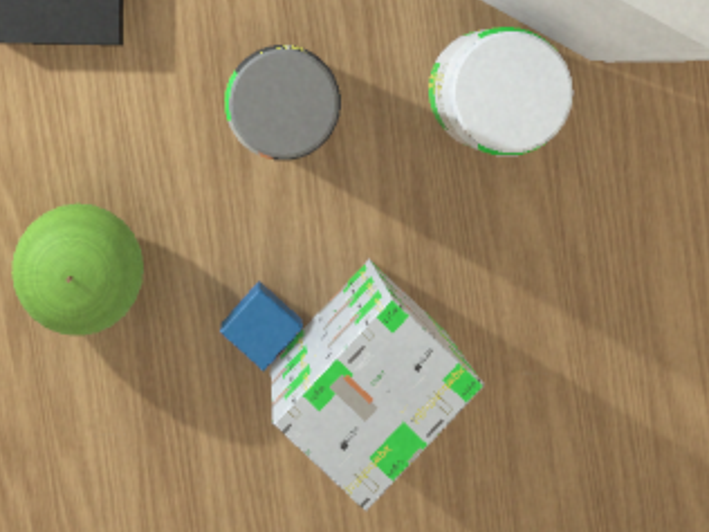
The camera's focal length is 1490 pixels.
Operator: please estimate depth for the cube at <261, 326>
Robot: 910mm
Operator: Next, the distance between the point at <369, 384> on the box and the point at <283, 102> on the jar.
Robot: 156mm
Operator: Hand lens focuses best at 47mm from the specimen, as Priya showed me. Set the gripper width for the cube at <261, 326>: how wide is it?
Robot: 37mm
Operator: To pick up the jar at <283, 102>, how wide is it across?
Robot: 60mm
